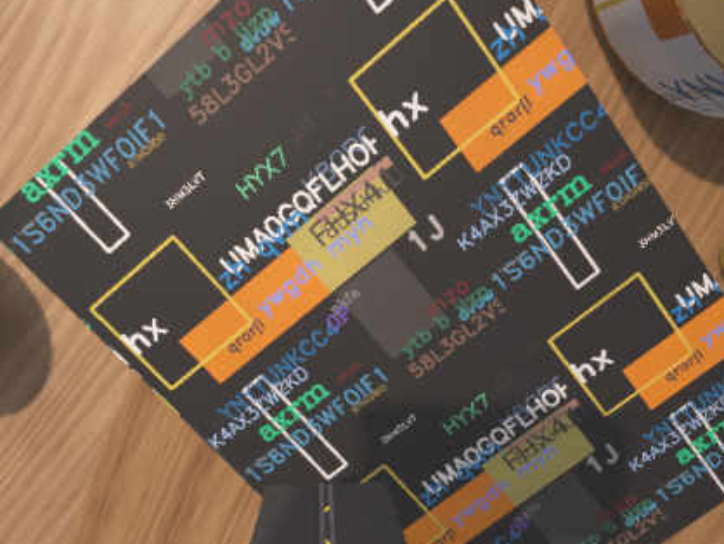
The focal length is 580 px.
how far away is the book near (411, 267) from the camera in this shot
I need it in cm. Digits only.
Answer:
13.4
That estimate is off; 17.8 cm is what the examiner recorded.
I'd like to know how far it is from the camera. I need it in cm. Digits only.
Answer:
17.8
